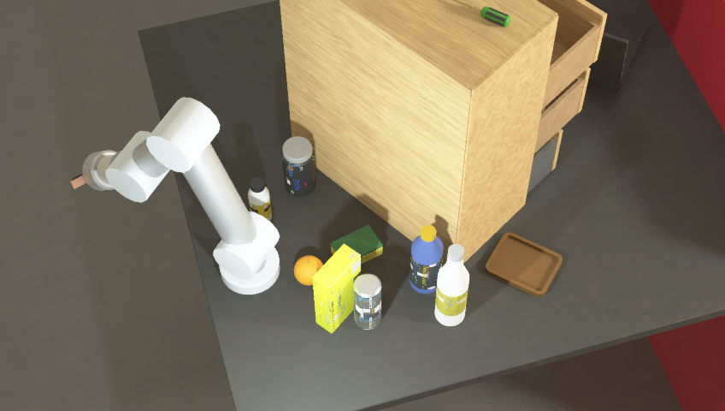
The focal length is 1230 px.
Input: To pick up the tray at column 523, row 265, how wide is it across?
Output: 14 cm.
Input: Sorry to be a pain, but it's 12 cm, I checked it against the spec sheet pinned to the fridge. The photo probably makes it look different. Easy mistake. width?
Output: 12 cm.
